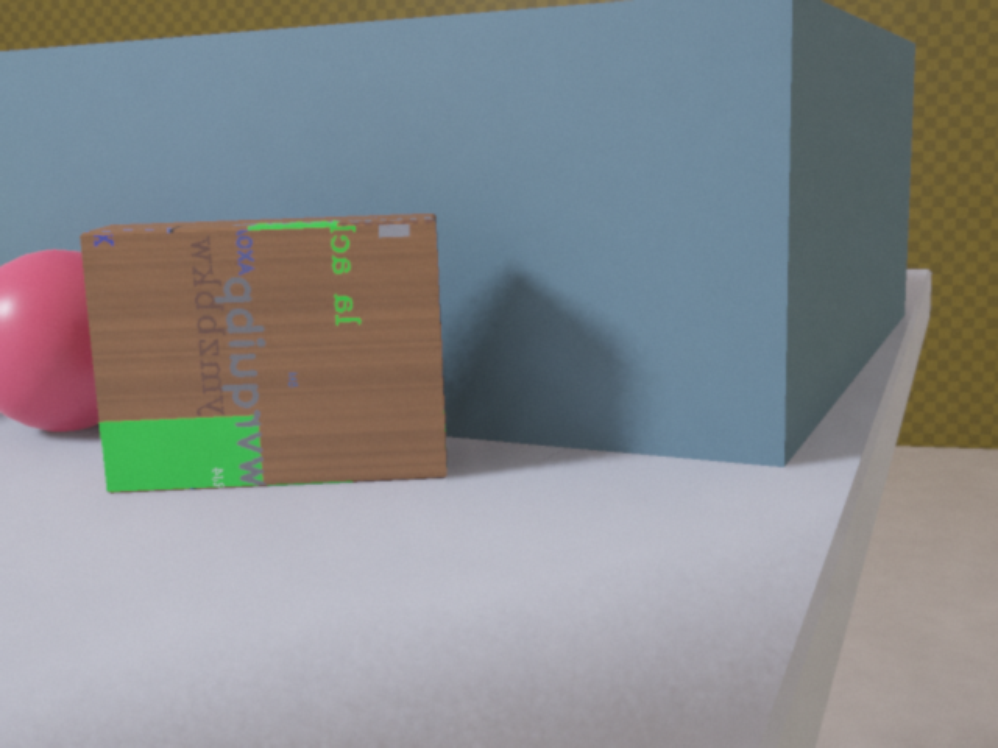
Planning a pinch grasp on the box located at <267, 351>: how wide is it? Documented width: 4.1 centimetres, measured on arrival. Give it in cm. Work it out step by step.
Physical size ≈ 4.1 cm (from the question)
There's nothing to calculate: the width is 4.1 cm.
